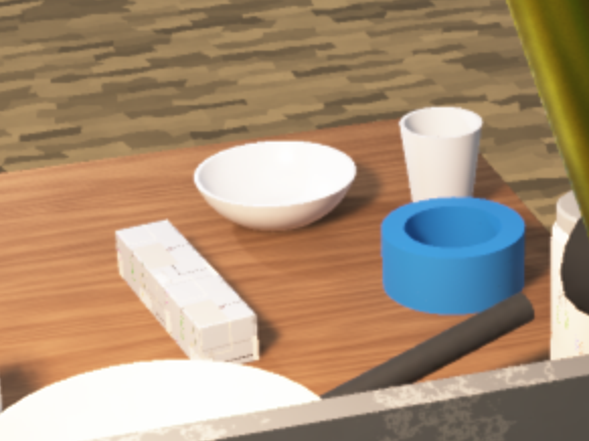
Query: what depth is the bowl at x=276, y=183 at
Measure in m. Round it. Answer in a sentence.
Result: The camera depth at the bowl at x=276, y=183 is 1.72 m.
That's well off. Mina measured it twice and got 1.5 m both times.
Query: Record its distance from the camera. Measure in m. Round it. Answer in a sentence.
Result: In camera coordinates, the bowl at x=276, y=183 has a depth of 1.5 m.
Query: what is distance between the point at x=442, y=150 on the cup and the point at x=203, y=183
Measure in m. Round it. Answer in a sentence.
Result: The straight-line distance between the point at x=442, y=150 on the cup and the point at x=203, y=183 is 0.18 m.
